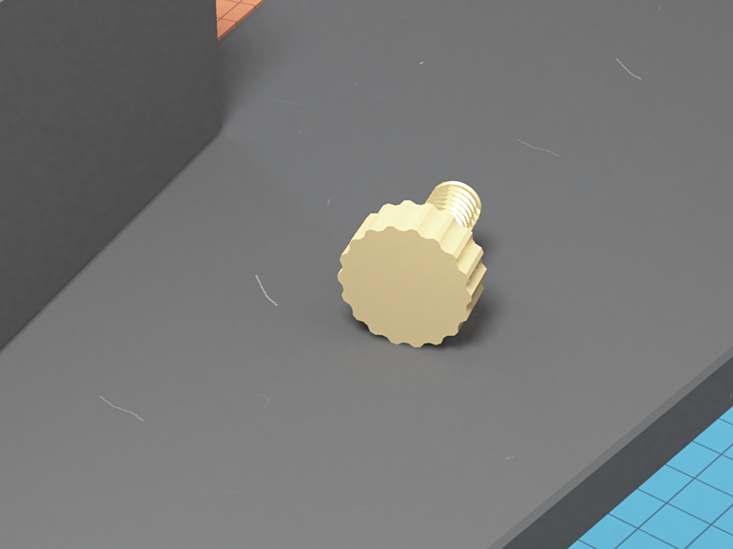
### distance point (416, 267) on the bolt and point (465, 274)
17 millimeters or so.

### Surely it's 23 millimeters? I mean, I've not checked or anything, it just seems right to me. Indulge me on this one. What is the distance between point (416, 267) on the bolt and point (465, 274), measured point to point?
17 millimeters

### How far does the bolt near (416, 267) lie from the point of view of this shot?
Around 656 millimeters.

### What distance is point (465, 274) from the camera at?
Somewhere near 651 millimeters.

